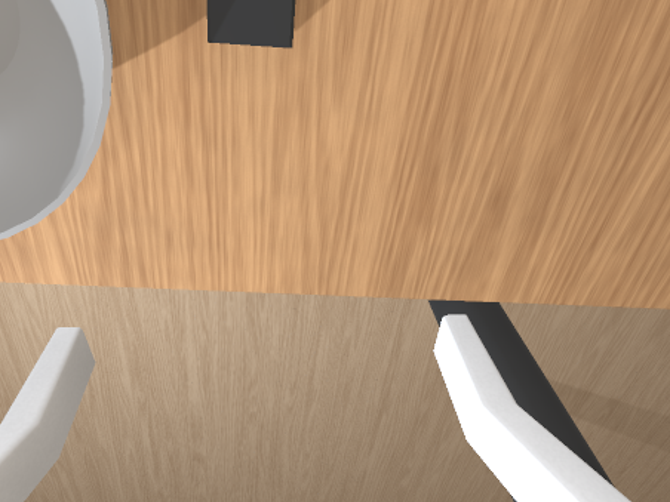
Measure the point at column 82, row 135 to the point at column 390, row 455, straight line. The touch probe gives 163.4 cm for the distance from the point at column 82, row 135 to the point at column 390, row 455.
163.4 cm
